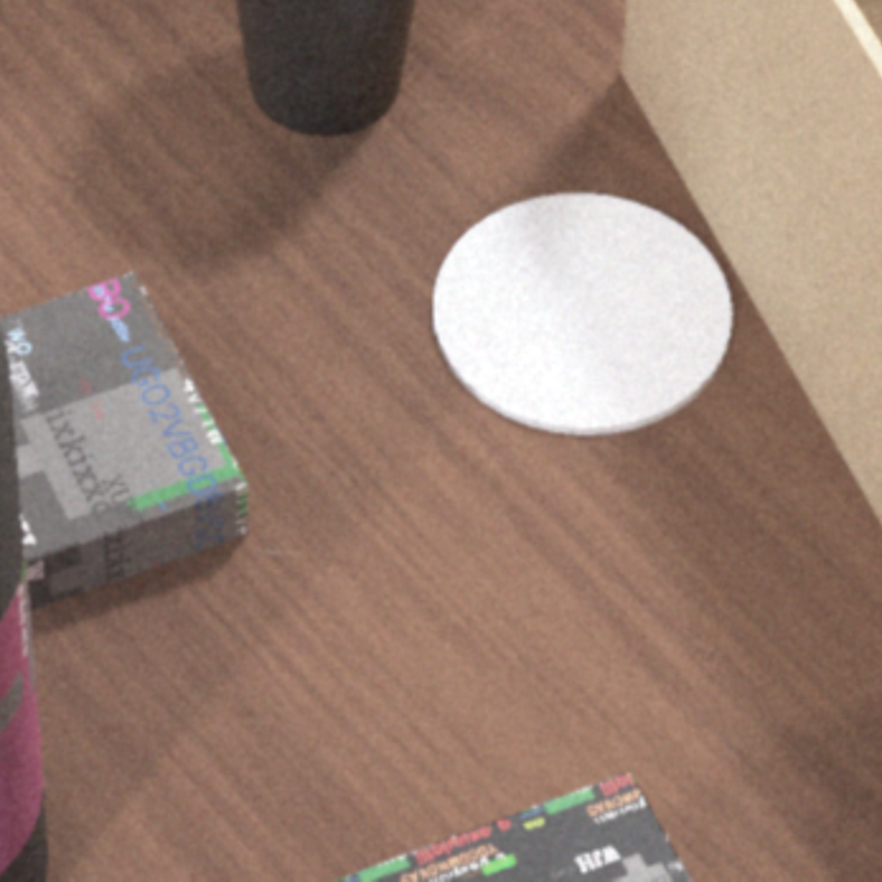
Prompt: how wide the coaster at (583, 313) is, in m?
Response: 0.09

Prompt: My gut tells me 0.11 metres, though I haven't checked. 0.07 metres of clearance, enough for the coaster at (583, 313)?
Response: No

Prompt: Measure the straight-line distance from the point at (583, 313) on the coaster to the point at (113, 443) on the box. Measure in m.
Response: 0.17

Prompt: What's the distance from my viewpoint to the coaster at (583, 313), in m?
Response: 1.47

